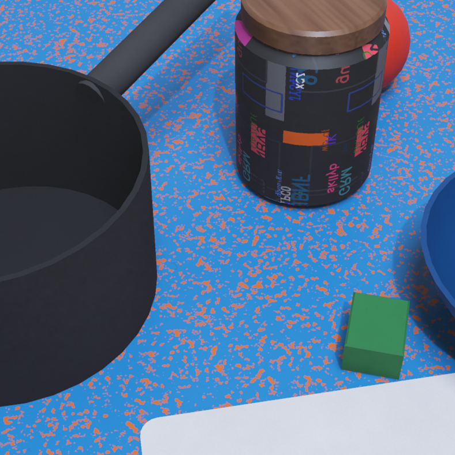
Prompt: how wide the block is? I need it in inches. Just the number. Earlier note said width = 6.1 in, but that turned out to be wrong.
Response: 1.2

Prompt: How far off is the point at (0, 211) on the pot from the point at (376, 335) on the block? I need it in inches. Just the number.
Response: 9.7

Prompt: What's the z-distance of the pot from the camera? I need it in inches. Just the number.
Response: 21.1

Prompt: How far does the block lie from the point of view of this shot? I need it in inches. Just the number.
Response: 17.4

